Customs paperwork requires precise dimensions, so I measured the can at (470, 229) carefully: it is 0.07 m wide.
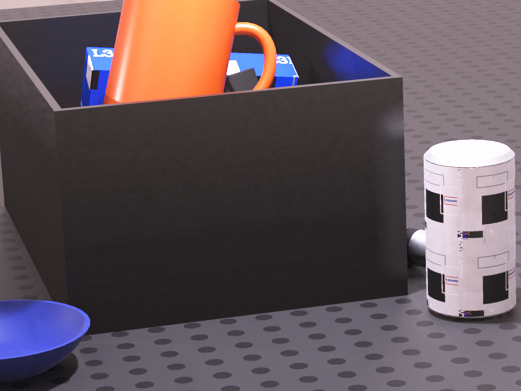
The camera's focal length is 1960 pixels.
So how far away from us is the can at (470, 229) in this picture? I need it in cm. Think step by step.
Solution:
Actual size = 7.0 cm (from the question)
Edges: (425, 231), (515, 230)
Apparent size = √((515 - 425)² + (231 - 230)²) = 90 px
Distance = focal length · actual size / apparent size = 1960 · 7.0 / 90 = 152.4 cm
